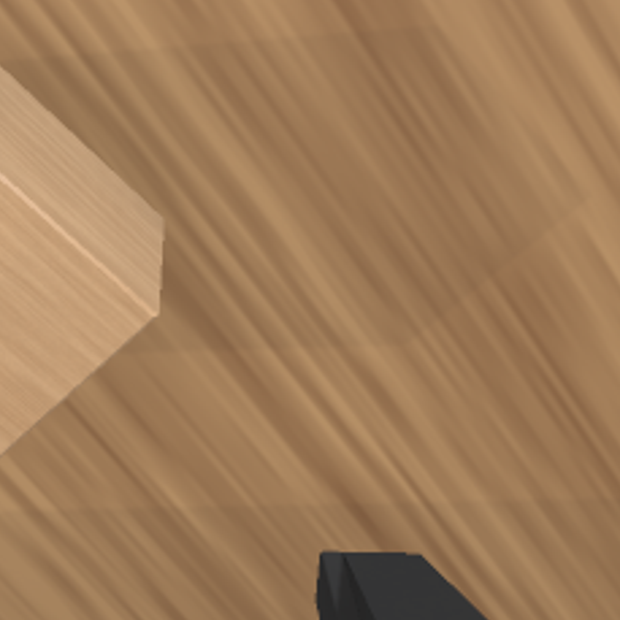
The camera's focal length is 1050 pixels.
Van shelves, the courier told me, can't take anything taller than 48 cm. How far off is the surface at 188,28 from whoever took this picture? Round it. 21 cm
